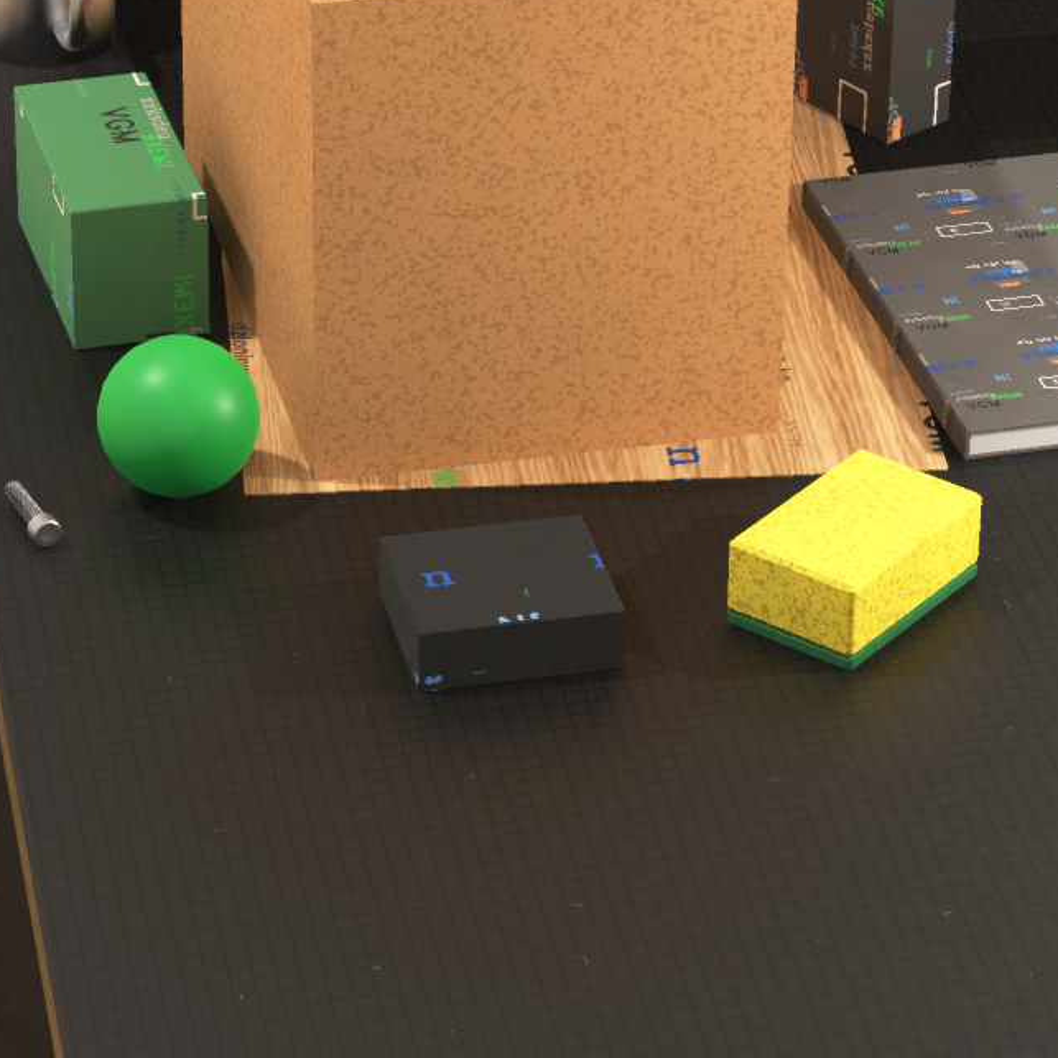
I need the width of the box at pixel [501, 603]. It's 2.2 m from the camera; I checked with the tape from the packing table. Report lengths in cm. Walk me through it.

Distance from the camera = 220.0 cm, as given
Edges: (389, 615), (615, 589)
Size in the image = √((615 − 389)² + (615 − 589)²) = 227 px
Focal length ≈ 5600 px
Physical size = distance from the camera × size in the image / focal length = 220.0 × 227 / 5600 = 8.9 cm
